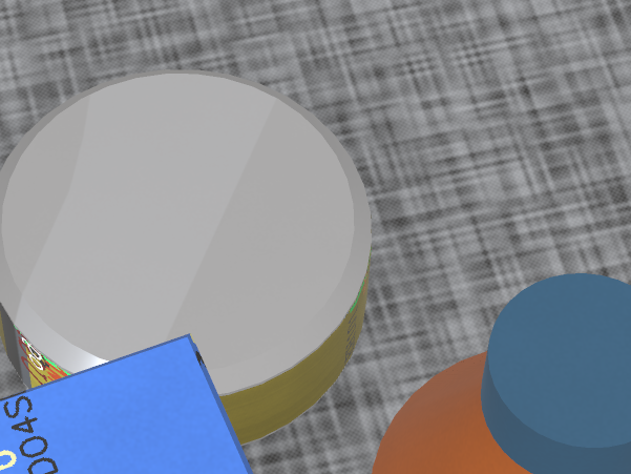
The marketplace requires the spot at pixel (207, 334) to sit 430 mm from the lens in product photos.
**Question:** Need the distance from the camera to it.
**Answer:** About 520 mm.

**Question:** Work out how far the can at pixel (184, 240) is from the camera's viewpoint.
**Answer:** About 532 mm.

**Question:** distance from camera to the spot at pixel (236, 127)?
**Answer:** About 548 mm.

